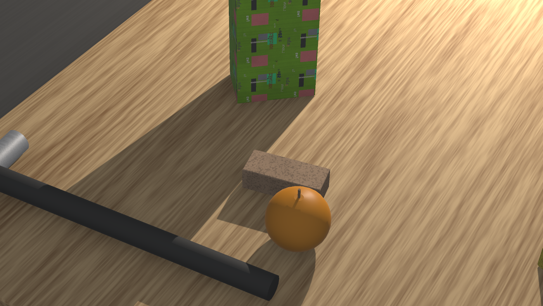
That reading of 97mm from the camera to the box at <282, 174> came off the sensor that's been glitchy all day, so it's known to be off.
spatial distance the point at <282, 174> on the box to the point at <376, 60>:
254mm
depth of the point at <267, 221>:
874mm
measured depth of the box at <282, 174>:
934mm
